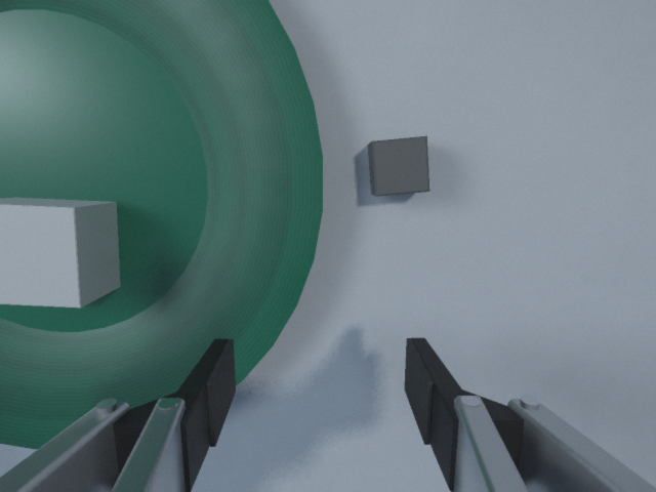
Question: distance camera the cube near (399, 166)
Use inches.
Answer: 6.9 inches

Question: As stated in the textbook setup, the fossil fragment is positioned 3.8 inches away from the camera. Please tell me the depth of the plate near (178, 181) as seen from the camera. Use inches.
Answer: 7.8 inches

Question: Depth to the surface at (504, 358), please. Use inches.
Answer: 8.5 inches

